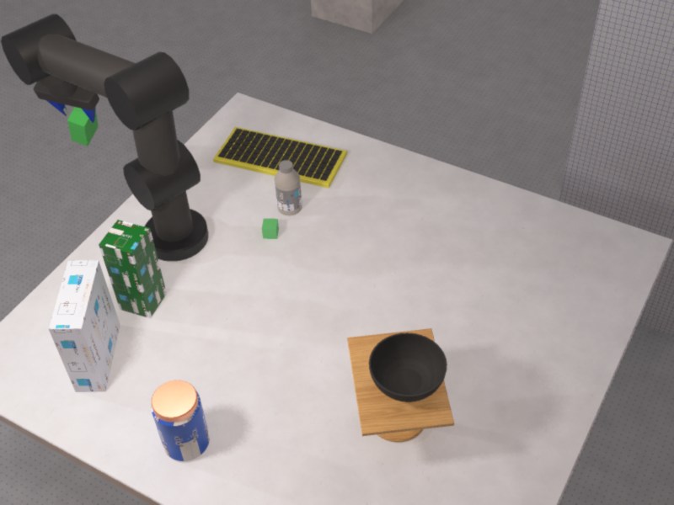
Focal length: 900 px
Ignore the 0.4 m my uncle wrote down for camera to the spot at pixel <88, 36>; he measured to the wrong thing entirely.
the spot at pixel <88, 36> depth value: 4.02 m
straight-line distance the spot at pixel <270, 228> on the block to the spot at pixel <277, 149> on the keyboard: 0.29 m
